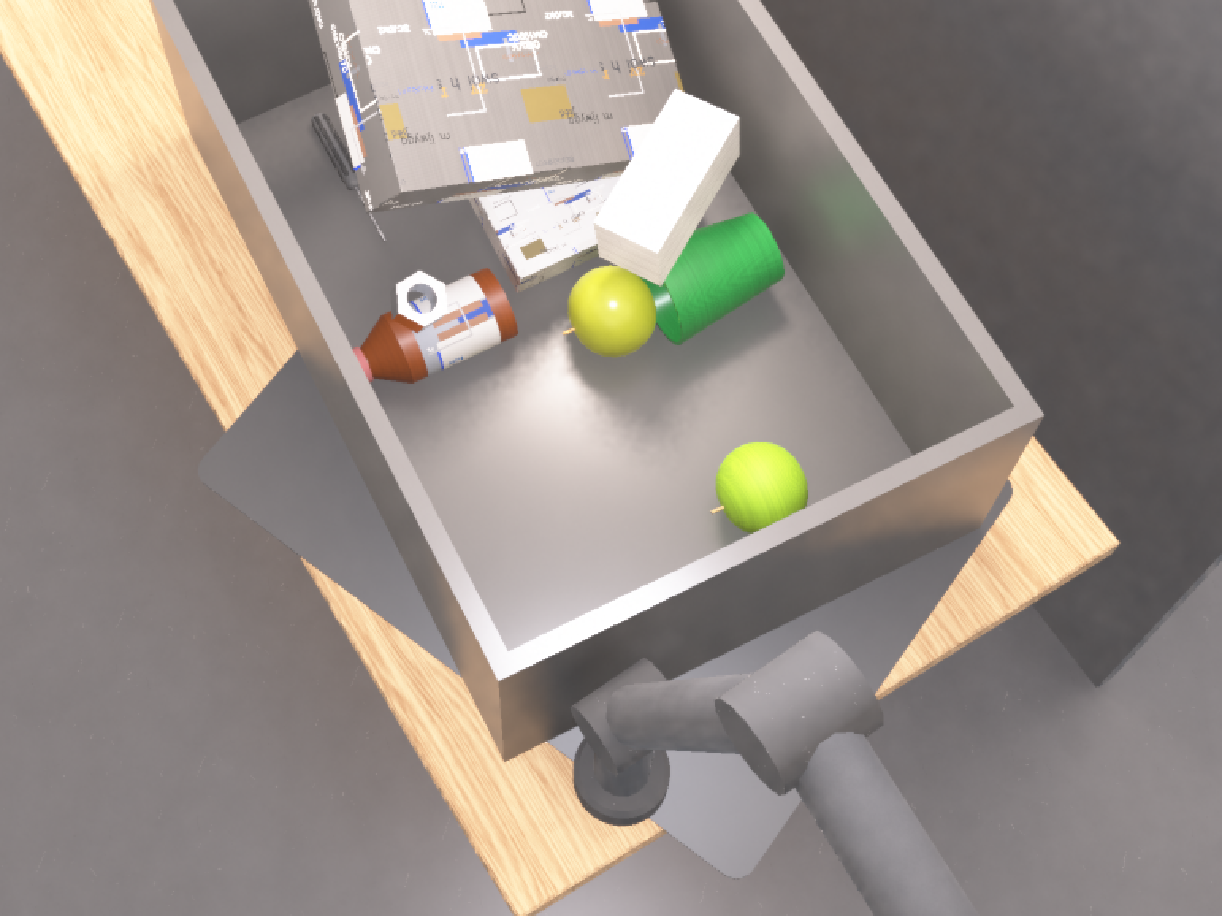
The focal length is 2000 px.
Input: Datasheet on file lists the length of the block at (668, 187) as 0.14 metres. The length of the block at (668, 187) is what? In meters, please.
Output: 0.14 metres
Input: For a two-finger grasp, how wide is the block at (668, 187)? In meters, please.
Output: 0.07 metres
